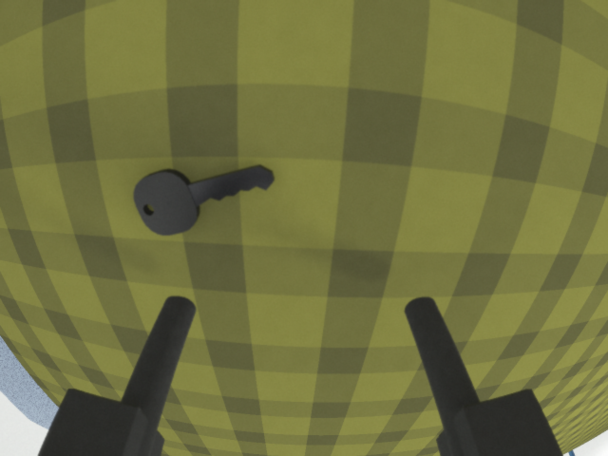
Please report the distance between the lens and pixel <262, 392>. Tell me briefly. The camera depth at pixel <262, 392> is 14.4 centimetres.
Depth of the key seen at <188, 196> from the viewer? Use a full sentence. The camera depth at the key seen at <188, 196> is 8.7 centimetres.
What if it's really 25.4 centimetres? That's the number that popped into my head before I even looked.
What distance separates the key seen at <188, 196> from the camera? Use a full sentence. Relative to the camera, the key seen at <188, 196> sits at a depth of 8.7 centimetres.
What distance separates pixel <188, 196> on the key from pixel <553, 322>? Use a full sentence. Going straight from pixel <188, 196> on the key to pixel <553, 322> covers 18.6 centimetres.
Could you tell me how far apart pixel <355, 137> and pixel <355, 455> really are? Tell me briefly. The distance from pixel <355, 137> to pixel <355, 455> is 24.1 centimetres.
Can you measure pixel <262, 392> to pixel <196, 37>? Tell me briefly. The 3D distance between pixel <262, 392> and pixel <196, 37> comes to 15.8 centimetres.
